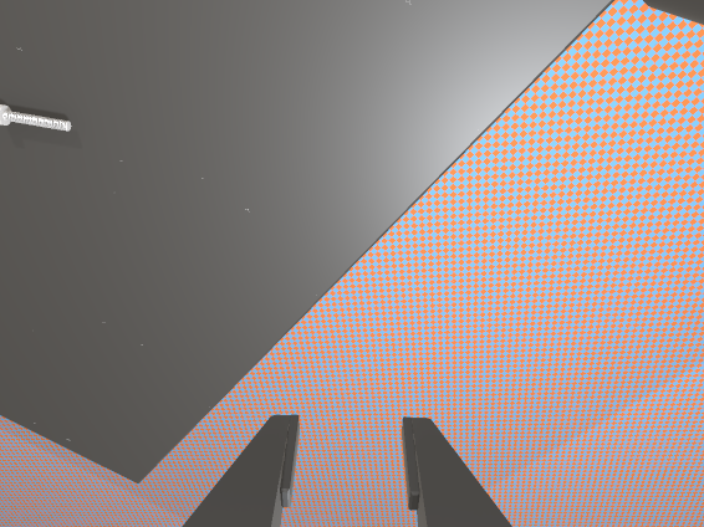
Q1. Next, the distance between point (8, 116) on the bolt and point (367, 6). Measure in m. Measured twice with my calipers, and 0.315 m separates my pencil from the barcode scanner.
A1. approximately 0.213 m

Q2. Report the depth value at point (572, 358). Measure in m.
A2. approximately 1.323 m

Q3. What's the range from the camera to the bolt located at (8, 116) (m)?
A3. approximately 0.306 m

